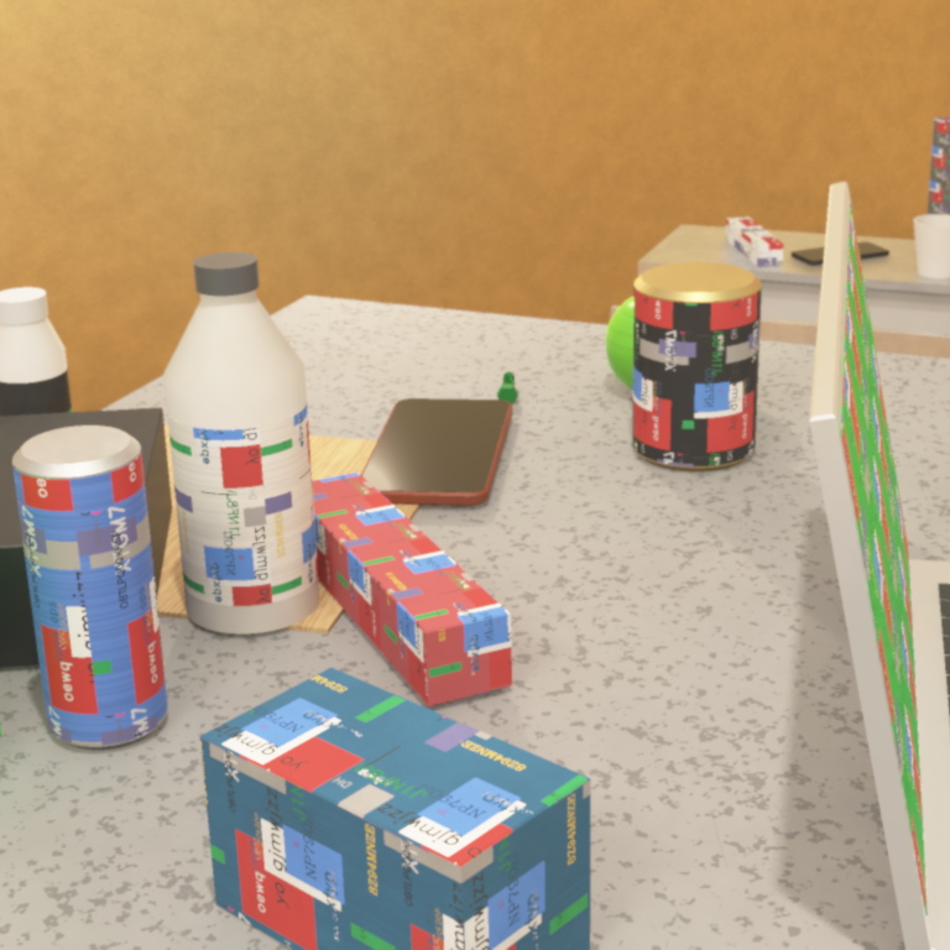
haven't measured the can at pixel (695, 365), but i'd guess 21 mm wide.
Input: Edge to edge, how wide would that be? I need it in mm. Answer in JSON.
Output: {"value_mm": 72}
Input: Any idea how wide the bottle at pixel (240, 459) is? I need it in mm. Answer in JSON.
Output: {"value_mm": 65}
